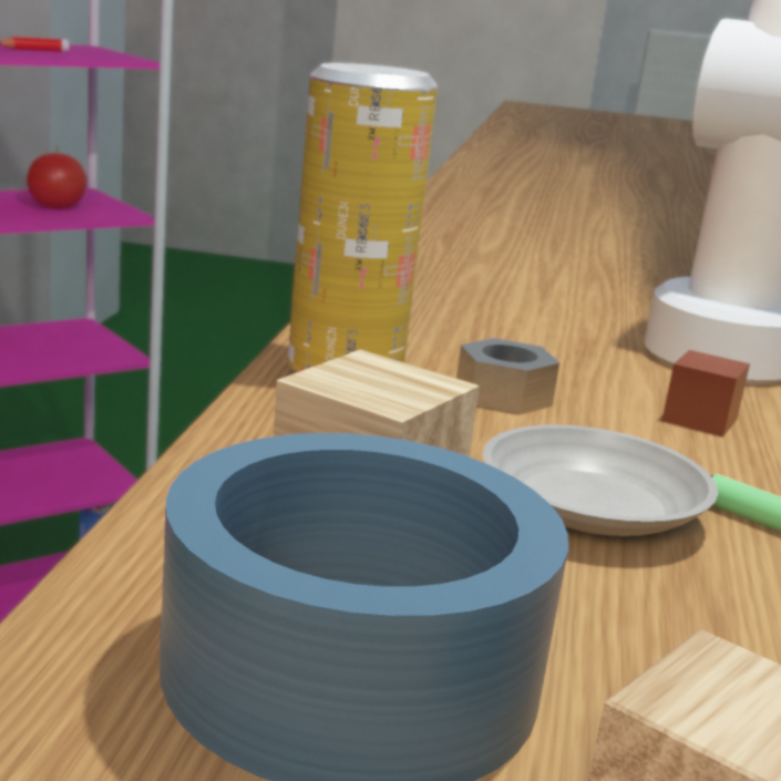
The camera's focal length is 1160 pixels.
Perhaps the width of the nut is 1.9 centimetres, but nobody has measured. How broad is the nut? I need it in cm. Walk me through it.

Distance ≈ 51.0 cm
Opposite edges: (458, 367), (555, 384)
Apparent size = √((555 - 458)² + (384 - 367)²) = 98 px
Physical size = distance · apparent size / focal length = 51.0 · 98 / 1160 = 4.3 cm
